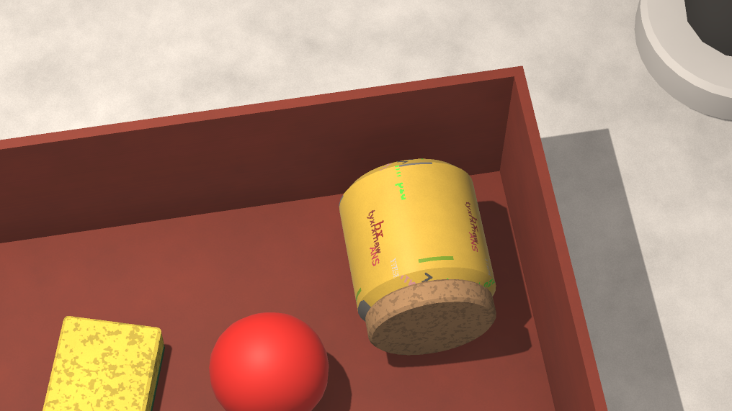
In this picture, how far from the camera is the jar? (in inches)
It's about 41.6 inches away.

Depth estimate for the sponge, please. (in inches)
Its depth is about 42.6 inches.

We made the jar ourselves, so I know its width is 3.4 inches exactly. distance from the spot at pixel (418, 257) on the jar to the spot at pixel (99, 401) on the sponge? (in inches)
It comes to 8.6 inches.

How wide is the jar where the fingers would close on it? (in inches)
You said it's 3.4 inches.

